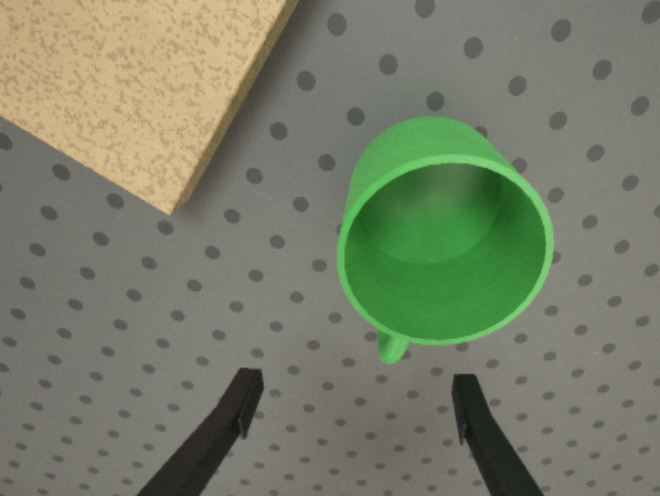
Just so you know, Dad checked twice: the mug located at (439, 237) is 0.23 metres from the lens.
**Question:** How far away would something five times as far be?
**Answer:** It works out to 1.15 metres.

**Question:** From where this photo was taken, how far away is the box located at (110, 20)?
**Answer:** The depth is 0.182 metres.

